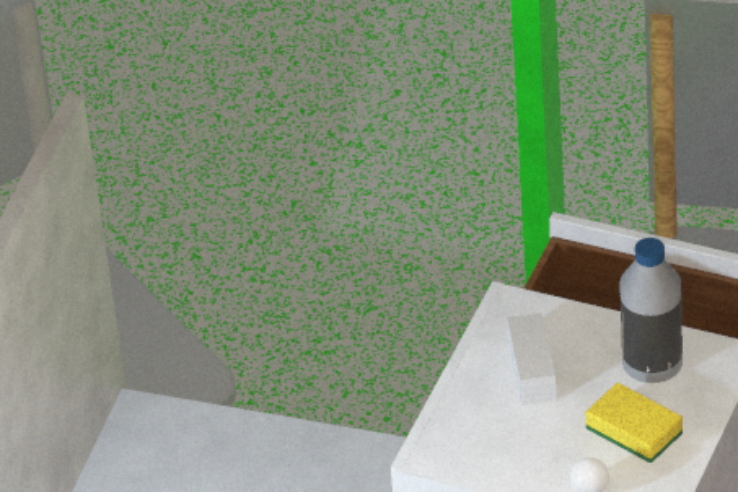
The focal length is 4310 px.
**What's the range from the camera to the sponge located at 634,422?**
Its depth is about 14.4 ft.

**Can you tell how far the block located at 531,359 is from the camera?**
14.5 ft from the camera.

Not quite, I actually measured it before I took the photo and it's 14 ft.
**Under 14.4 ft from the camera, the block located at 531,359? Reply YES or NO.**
YES.

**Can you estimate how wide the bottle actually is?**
0.2 ft wide.

